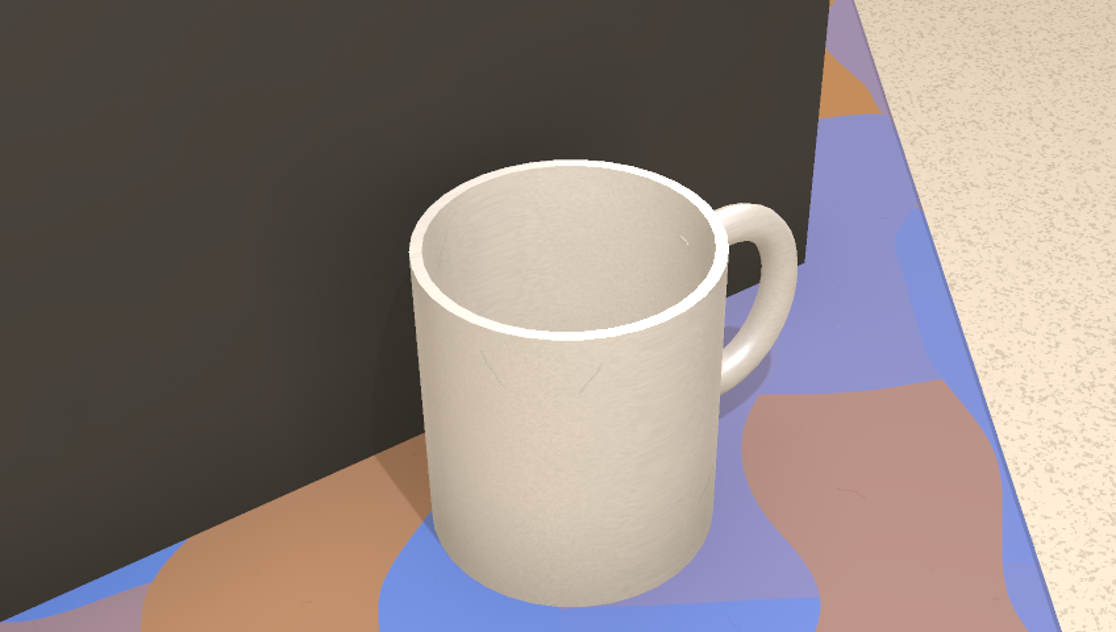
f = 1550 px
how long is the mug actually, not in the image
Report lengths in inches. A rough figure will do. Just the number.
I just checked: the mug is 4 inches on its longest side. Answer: 4
